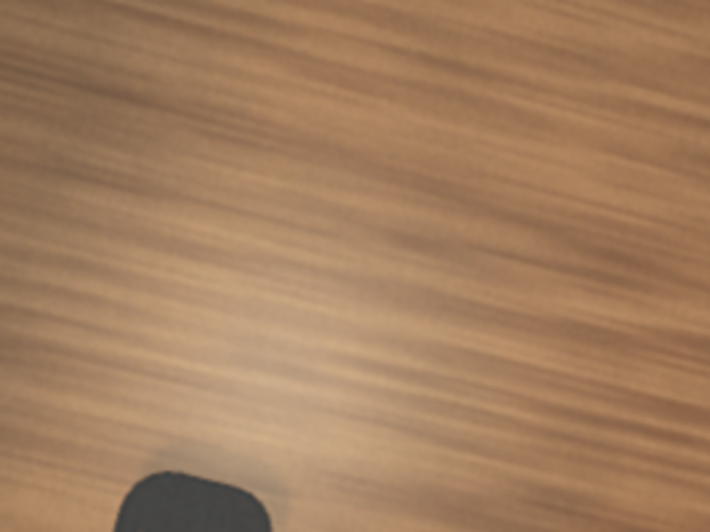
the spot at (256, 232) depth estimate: 216 millimetres
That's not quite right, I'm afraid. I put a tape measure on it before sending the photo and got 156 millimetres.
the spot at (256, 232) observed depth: 156 millimetres
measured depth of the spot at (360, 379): 155 millimetres
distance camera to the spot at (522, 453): 156 millimetres
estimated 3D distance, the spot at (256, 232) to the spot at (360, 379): 23 millimetres
